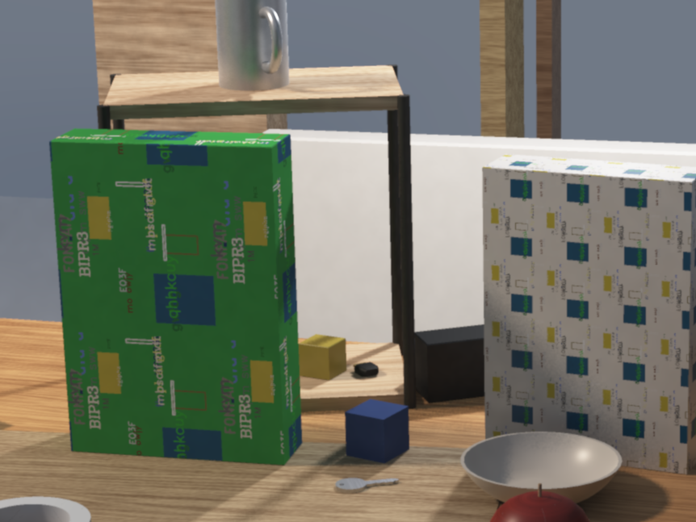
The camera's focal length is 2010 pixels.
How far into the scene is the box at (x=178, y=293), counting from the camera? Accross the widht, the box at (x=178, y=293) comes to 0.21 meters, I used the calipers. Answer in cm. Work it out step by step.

Actual size = 21.0 cm (as stated)
Endpoints: (61, 301), (295, 292)
Size in the image = √((295 - 61)² + (301 - 292)²) = 234 px
Distance = focal length × actual size / size in the image = 2010 × 21.0 / 234 = 180.4 cm
